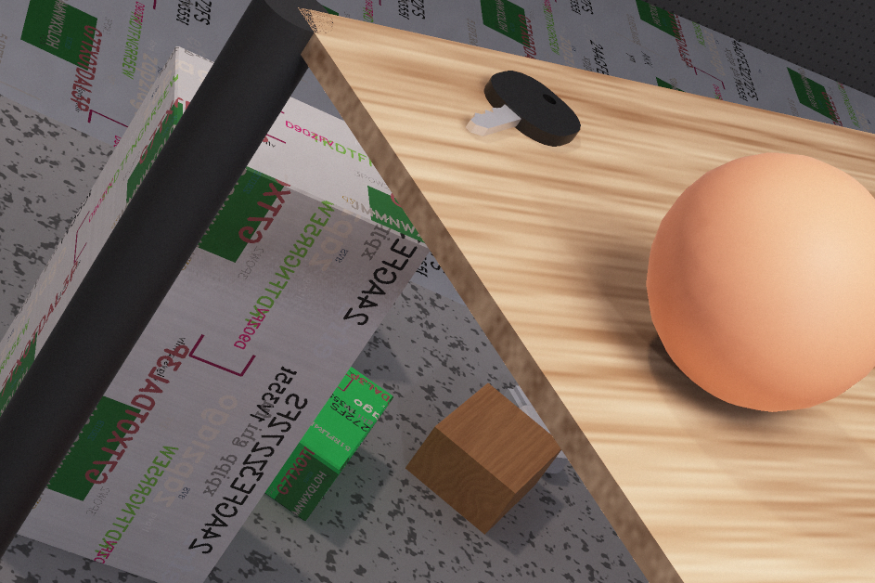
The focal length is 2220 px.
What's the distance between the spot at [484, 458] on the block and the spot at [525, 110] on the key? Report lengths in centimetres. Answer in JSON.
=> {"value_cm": 43.1}
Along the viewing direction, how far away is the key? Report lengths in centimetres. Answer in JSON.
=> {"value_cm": 55}
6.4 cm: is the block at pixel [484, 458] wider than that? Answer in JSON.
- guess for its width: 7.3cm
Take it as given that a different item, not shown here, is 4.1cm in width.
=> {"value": false}
